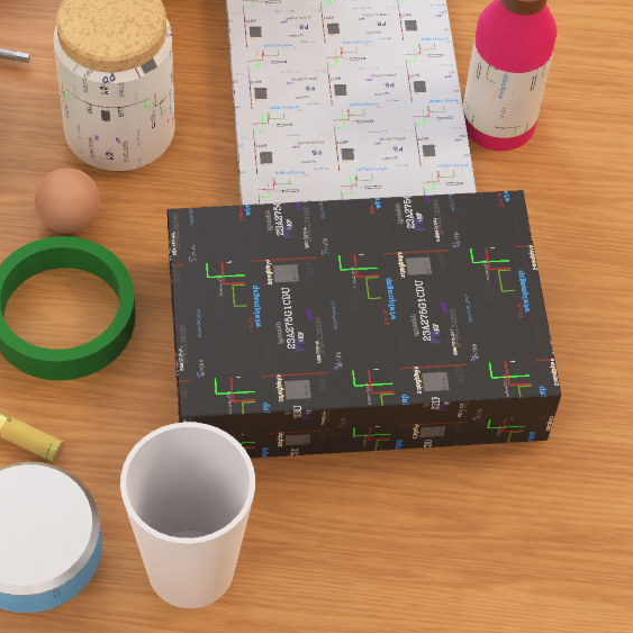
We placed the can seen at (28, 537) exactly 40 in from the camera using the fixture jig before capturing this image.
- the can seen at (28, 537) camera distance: 40 in
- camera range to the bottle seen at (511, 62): 45 in
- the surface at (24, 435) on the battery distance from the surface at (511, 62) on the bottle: 14 in
